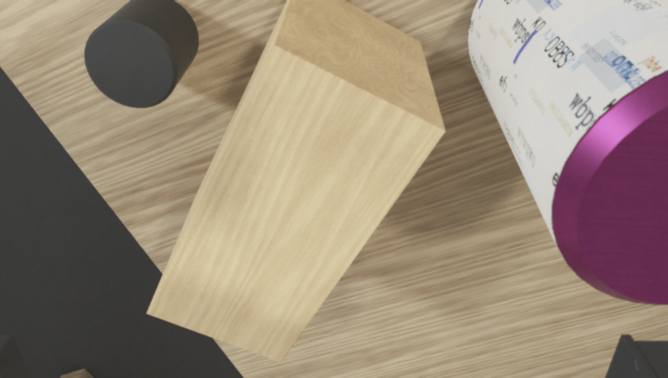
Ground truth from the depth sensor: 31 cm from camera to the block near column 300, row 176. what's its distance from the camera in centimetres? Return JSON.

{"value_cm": 31}

